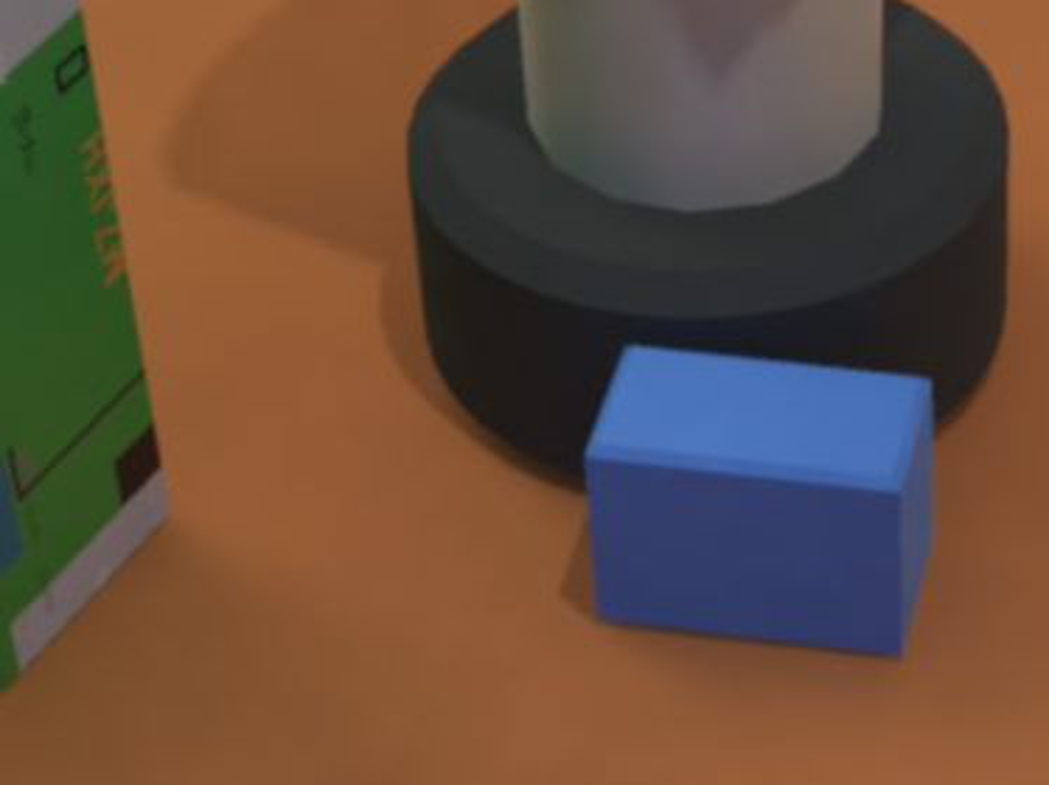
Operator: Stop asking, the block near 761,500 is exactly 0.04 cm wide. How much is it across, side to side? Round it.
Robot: About 0.04 meters, going by the photo. Is 0.04 cm a typo?
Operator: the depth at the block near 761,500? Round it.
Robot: 0.45 meters
